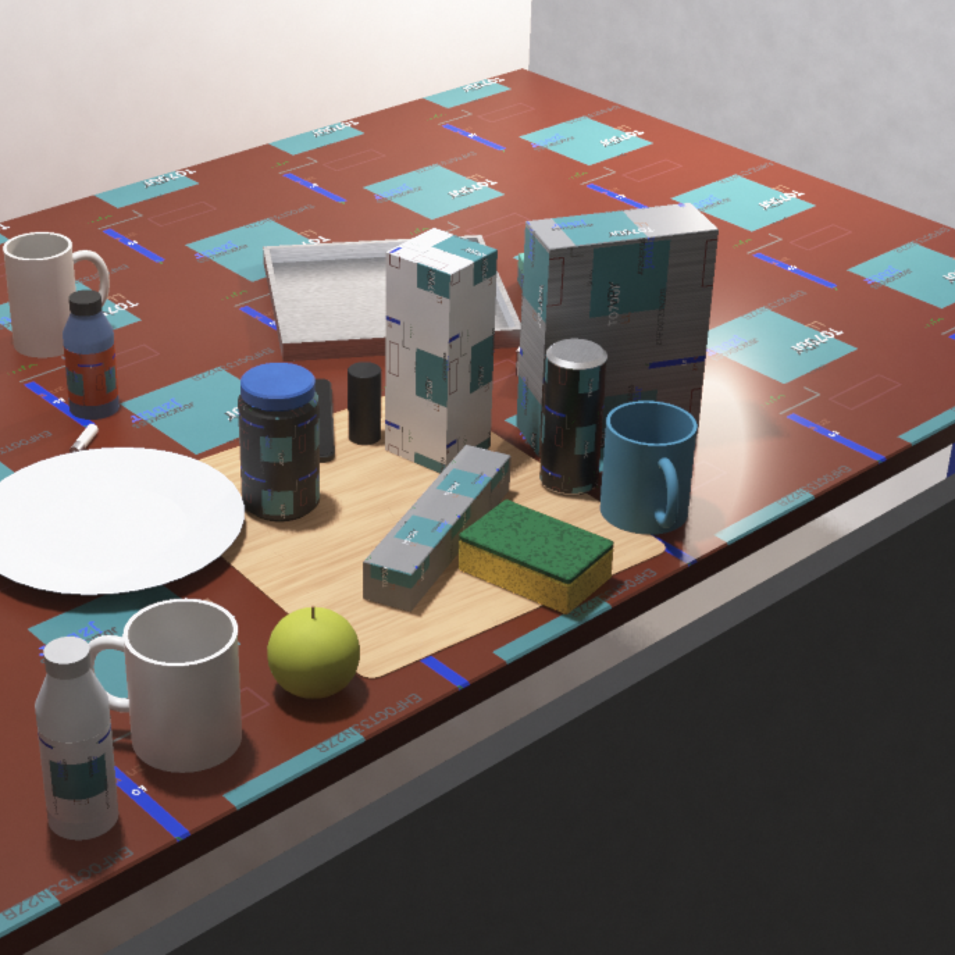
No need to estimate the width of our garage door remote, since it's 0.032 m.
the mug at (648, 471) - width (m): 0.07
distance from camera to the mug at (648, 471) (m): 1.61
